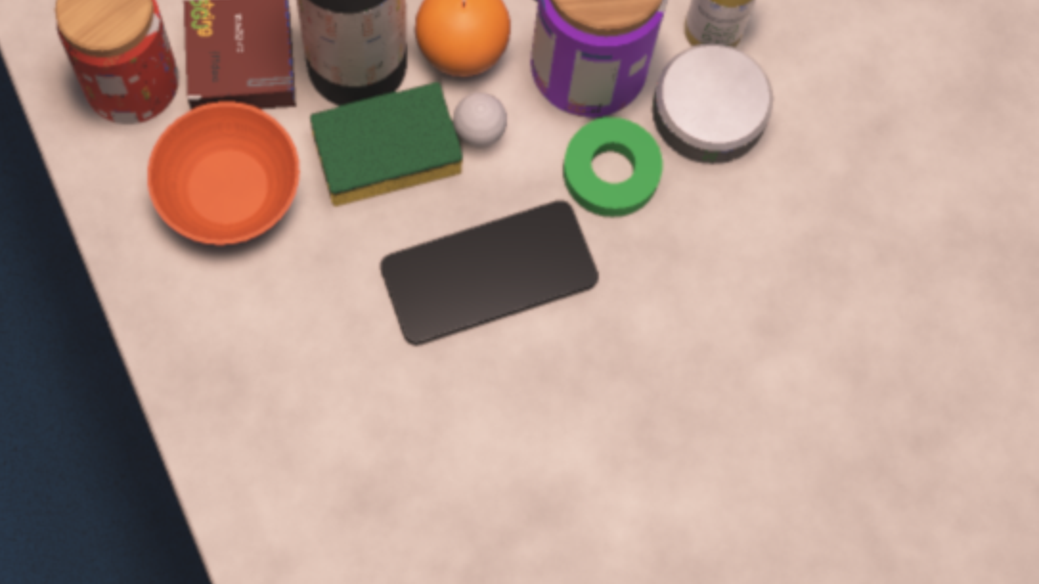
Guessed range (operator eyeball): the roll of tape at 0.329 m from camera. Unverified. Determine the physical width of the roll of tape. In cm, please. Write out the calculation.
Depth ≈ 122.3 cm
Edge pixels: (566, 158), (659, 177)
Size in pixels = sqrt((659 - 566)^2 + (177 - 158)^2) = 95 px
Focal length ≈ 1690 px
True size = depth * size in pixels / focal length = 122.3 * 95 / 1690 = 6.9 cm
